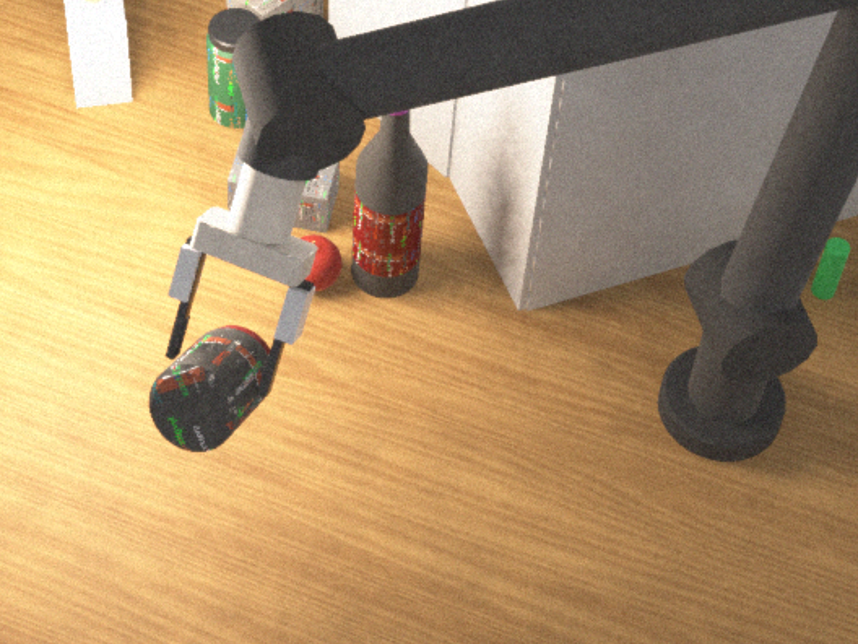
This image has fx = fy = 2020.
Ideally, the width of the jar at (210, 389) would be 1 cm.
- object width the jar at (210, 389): 8 cm
